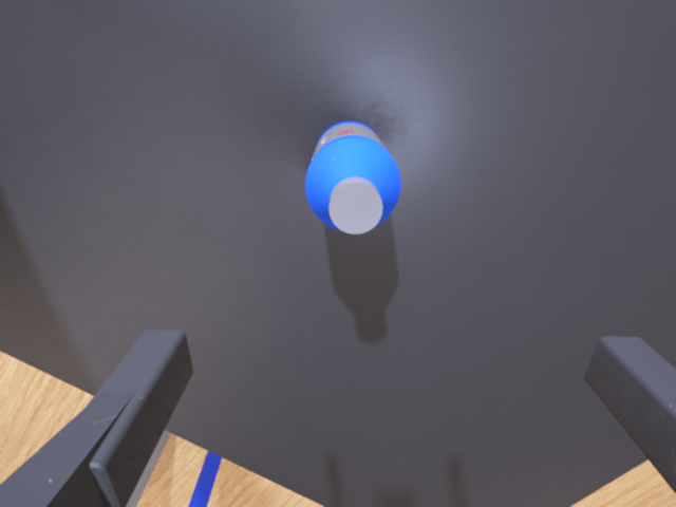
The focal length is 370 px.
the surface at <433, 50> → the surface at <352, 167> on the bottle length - 16.1 centimetres
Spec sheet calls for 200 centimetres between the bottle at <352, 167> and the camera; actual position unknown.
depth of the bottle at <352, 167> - 22.3 centimetres
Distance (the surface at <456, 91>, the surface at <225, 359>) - 37.7 centimetres
